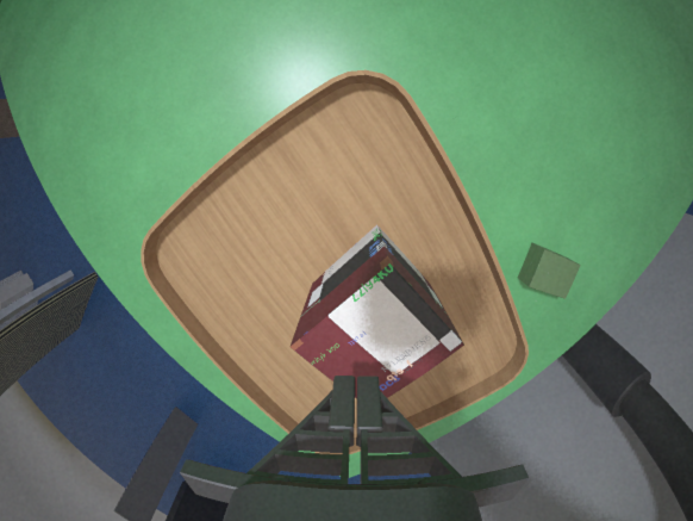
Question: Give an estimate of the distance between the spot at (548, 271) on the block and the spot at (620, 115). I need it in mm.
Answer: 176mm

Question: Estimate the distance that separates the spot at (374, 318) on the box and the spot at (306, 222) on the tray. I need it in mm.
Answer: 96mm

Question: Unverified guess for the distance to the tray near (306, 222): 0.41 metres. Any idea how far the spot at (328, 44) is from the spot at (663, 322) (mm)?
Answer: 730mm

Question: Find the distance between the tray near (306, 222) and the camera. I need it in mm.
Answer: 197mm

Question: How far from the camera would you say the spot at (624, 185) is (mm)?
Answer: 175mm

